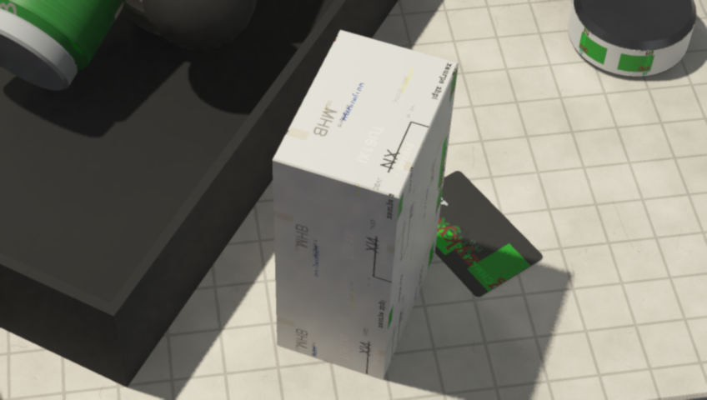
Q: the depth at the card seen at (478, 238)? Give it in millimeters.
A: Approx. 897 mm
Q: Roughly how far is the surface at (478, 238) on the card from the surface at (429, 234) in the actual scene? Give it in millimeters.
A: Approx. 64 mm
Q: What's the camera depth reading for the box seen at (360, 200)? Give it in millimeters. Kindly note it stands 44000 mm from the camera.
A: That 44000 mm doesn't fit this picture. I'd estimate 709 mm.
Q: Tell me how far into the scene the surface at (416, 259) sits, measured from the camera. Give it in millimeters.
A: Approx. 819 mm
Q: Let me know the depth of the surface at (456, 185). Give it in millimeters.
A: Approx. 923 mm
